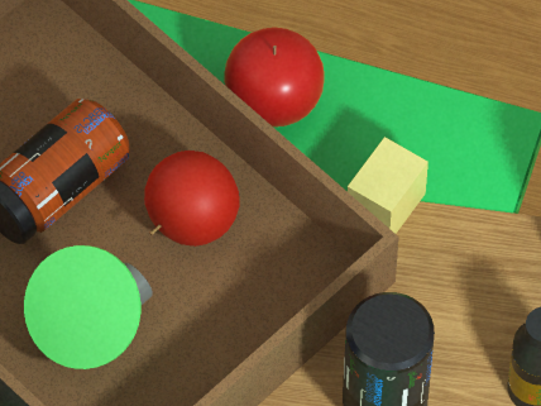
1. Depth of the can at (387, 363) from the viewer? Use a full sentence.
Along the camera's viewing axis, the can at (387, 363) is 3.04 metres out.
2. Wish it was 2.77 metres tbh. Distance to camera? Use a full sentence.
The can at (387, 363) has a depth from the camera of 3.04 metres.
